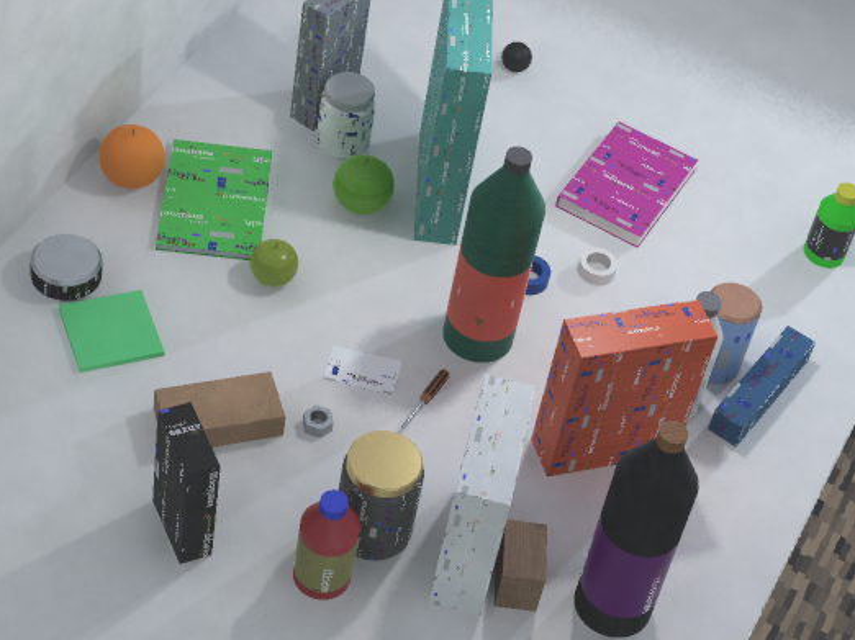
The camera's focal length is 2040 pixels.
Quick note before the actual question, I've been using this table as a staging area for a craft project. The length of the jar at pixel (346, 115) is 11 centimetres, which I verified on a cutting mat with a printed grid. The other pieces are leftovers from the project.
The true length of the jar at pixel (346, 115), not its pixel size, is 11 centimetres.
